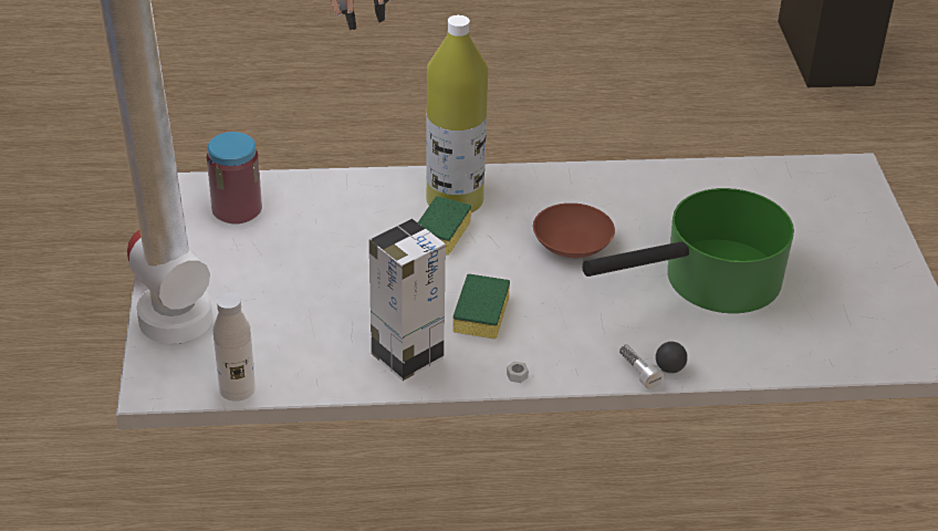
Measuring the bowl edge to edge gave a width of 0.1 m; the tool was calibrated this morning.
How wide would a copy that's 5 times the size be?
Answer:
0.5 m
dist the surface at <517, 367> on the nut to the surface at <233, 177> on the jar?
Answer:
approximately 0.43 m
